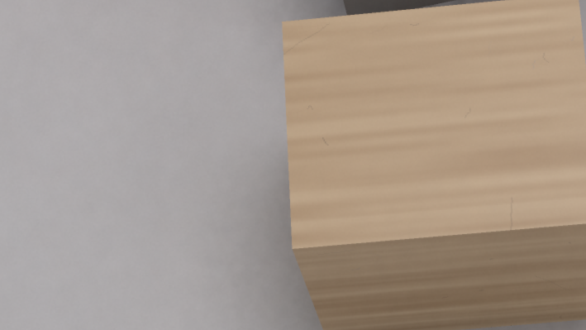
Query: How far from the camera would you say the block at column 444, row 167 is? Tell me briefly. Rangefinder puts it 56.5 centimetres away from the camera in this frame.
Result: Depth: 56.5 centimetres.
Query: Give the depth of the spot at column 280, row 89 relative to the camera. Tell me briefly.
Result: That's 66.9 centimetres.
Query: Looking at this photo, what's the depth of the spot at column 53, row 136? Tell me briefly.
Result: The depth is 67.3 centimetres.
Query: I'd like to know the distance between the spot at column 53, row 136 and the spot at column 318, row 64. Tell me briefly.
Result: Straight line: 12.5 centimetres.
